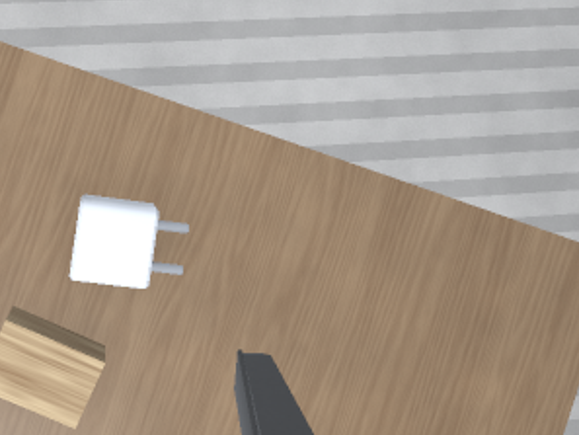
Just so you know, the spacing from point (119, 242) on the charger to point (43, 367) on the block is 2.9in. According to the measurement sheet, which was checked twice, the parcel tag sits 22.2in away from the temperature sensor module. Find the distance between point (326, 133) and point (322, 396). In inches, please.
about 5.9in
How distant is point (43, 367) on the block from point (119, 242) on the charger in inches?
2.9in
